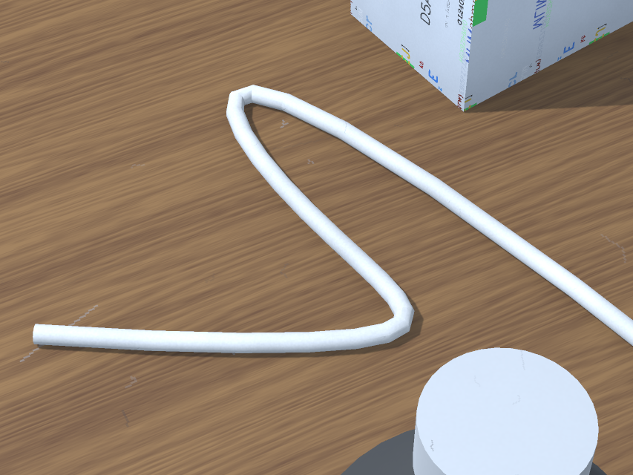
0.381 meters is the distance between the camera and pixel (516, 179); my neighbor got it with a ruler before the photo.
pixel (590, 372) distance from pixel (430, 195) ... 0.065 meters.
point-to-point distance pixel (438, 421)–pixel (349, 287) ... 0.177 meters.
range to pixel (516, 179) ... 0.381 meters.
